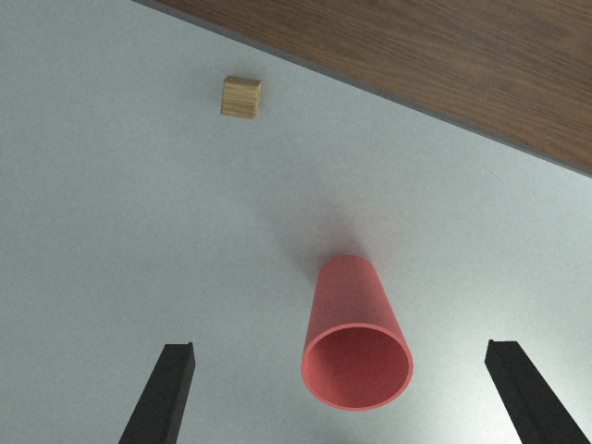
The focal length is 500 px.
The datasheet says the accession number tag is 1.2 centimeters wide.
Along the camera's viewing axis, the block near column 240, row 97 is 35 centimeters out.
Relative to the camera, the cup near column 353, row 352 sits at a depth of 39 centimeters.
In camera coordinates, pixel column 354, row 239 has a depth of 42 centimeters.
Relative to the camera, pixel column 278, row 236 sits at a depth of 42 centimeters.
